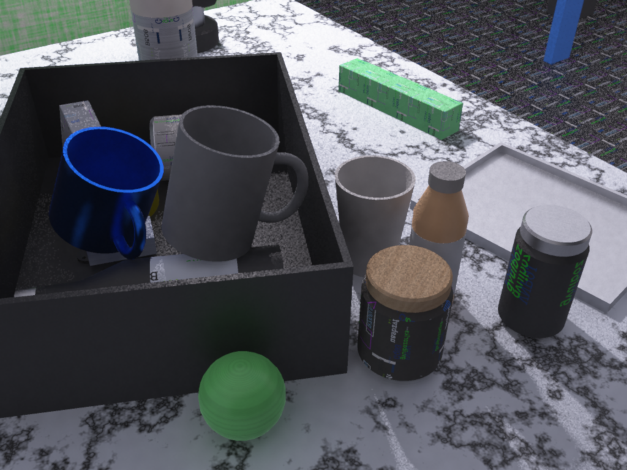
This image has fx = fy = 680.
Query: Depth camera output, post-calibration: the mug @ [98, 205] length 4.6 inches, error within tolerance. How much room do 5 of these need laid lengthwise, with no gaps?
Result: 23 inches
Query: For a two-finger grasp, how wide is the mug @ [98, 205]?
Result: approximately 3.3 inches
